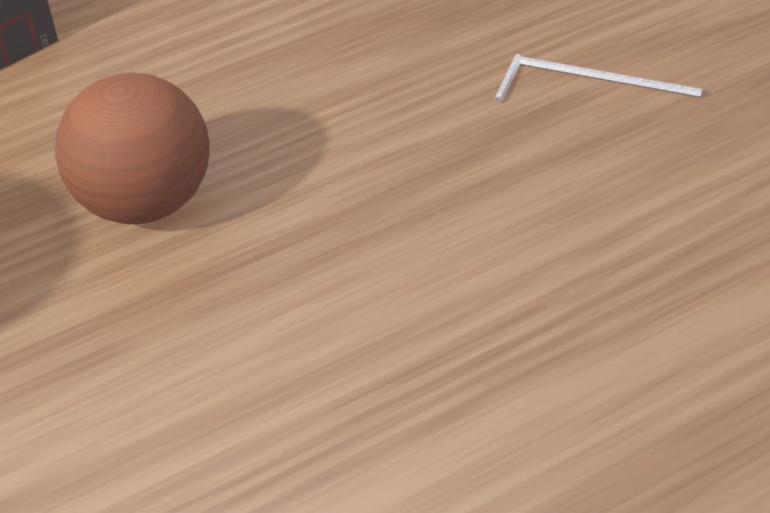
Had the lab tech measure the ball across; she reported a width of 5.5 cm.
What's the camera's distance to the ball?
51.9 cm
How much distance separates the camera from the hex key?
61.1 cm
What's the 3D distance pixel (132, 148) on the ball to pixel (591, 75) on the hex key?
19.9 cm
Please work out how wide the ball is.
5.5 cm
